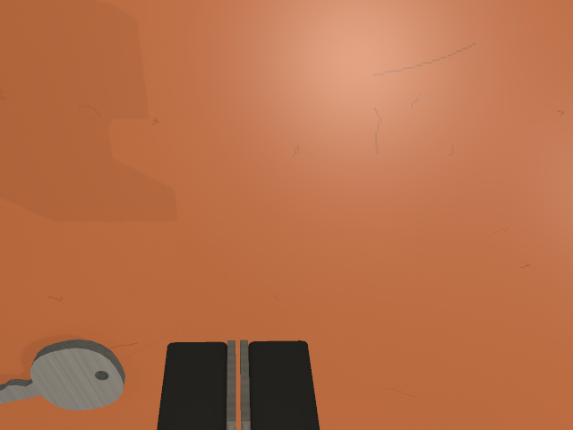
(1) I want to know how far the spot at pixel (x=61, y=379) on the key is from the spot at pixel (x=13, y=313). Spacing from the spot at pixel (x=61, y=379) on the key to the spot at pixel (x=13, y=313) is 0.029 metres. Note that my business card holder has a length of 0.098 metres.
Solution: 0.029 metres
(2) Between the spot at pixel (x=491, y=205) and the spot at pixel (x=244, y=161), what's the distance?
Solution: roughly 0.073 metres
